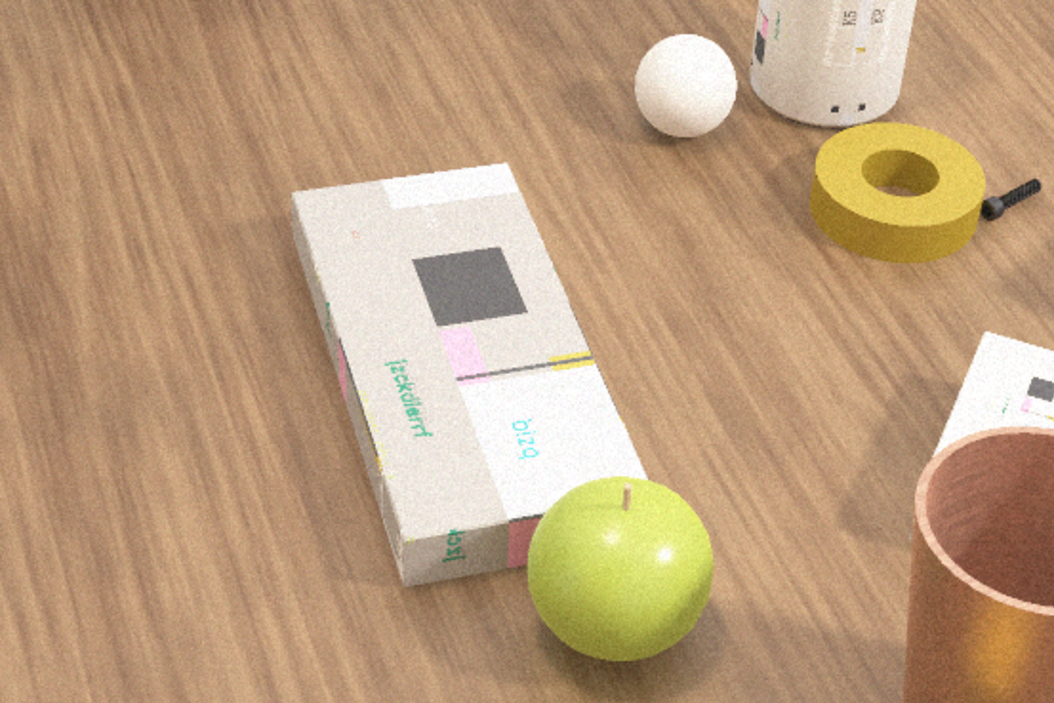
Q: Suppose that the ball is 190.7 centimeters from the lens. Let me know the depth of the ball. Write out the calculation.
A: Distance from the camera = 190.7 cm (from the question)
No estimate is needed, so the answer is 190.7 cm.
